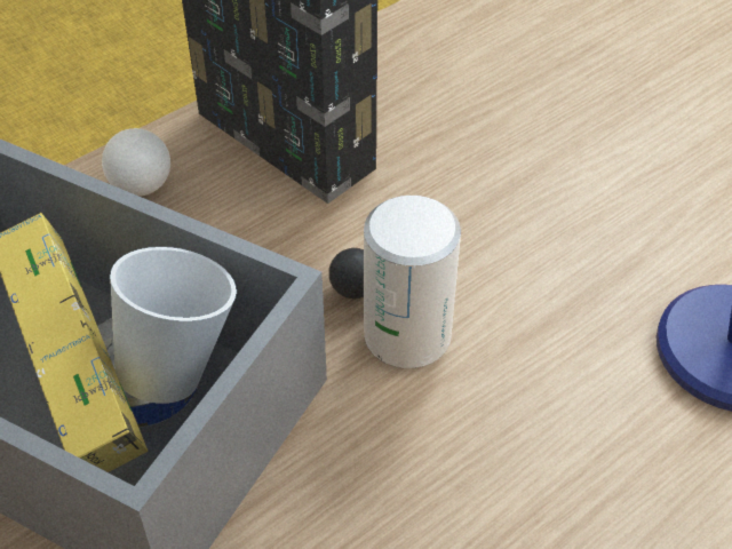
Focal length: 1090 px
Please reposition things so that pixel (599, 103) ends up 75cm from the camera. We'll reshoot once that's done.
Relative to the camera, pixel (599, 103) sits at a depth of 101cm.
